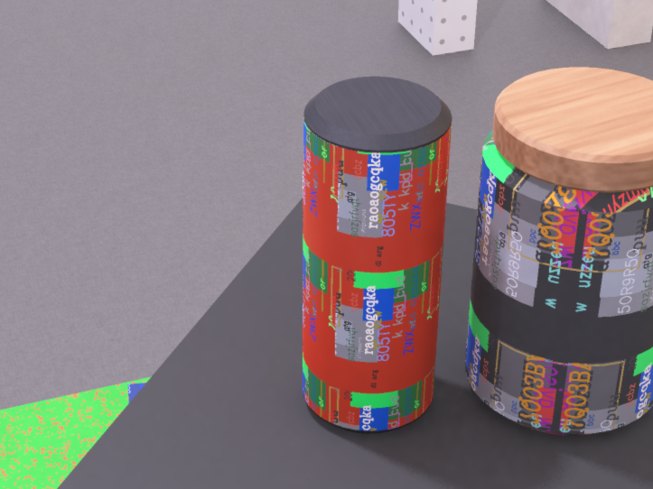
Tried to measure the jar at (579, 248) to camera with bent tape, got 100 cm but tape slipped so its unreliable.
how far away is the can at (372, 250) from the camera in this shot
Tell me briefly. Maybe 50.9 cm.
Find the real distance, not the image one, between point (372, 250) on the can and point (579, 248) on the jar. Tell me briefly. About 7.4 cm, straight-line.
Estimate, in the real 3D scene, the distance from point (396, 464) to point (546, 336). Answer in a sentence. I'd say 7.6 cm.
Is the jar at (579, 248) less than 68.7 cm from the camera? Yep.
